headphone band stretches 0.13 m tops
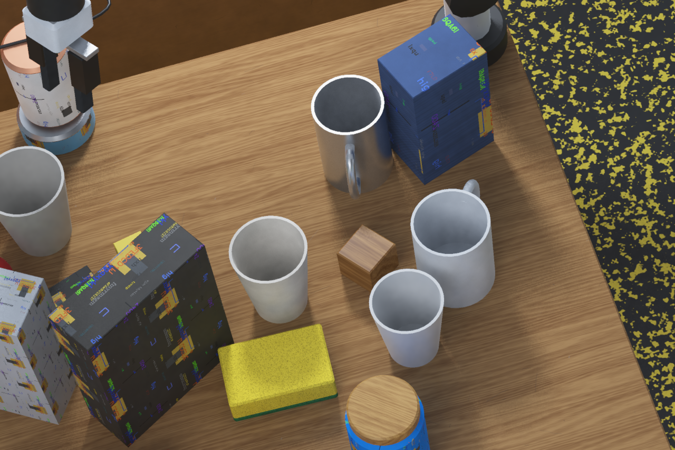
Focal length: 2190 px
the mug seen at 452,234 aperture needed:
0.08 m
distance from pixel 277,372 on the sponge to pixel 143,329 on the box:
0.17 m
